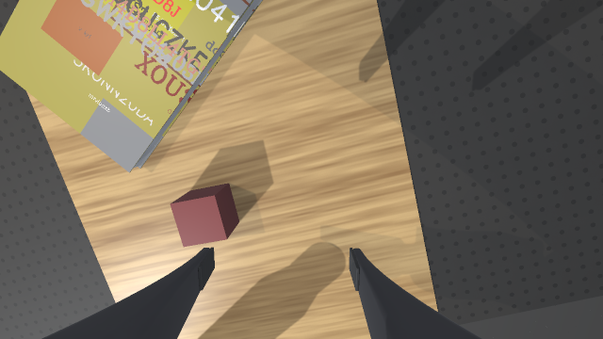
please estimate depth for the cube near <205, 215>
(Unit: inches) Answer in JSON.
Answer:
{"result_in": 8.5}
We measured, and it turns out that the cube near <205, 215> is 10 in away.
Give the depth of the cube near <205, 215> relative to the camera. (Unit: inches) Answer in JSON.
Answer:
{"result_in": 10}
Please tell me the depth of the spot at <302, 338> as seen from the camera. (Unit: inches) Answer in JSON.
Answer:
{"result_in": 12.5}
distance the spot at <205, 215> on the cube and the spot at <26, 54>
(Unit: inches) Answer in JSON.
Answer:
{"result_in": 7.8}
